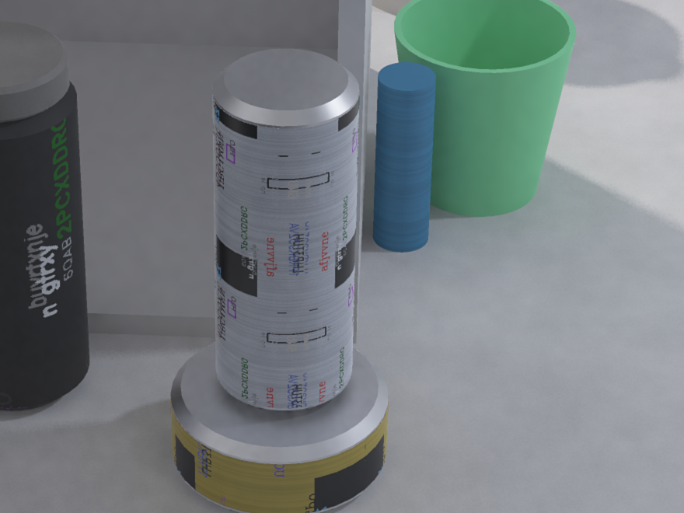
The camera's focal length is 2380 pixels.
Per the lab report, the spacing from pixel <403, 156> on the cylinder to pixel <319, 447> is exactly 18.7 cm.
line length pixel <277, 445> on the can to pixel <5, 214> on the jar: 13.7 cm
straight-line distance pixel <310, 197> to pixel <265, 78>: 4.6 cm
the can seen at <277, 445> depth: 89.9 cm
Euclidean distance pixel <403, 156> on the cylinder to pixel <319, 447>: 18.7 cm
